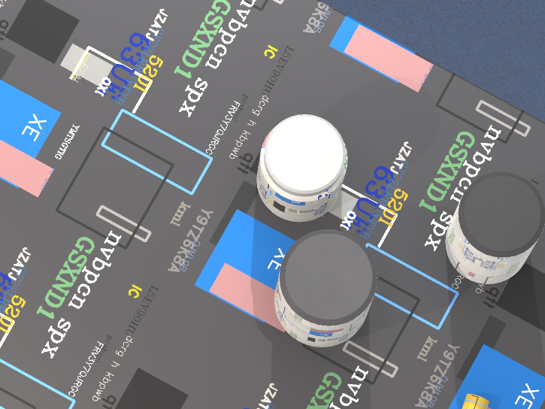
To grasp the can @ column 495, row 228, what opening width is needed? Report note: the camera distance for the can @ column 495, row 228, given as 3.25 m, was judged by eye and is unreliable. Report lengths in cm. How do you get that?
Distance from the camera ≈ 270.5 cm
Edge pixels: (456, 209), (533, 247)
Size in pixels = √((533 − 456)² + (247 − 209)²) = 86 px
Focal length ≈ 3590 px
Real size = distance from the camera × size in pixels ÷ focal length = 270.5 × 86 ÷ 3590 = 6.5 cm
